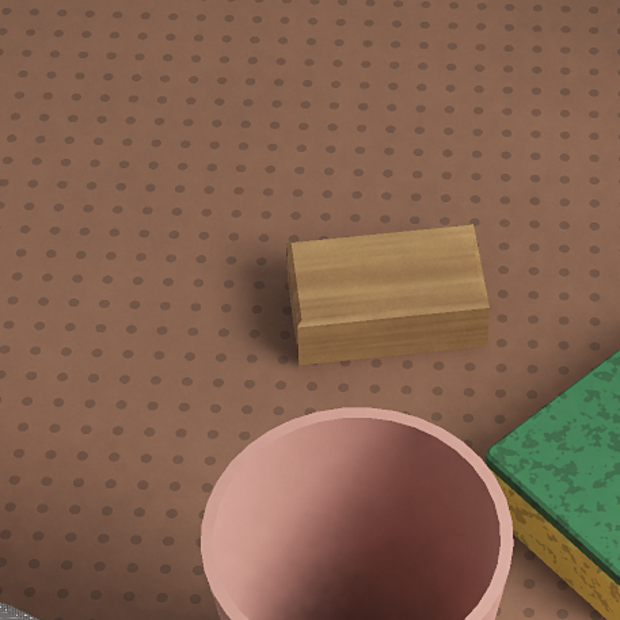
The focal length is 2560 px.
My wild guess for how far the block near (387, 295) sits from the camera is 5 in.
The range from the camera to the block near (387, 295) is 29 in.
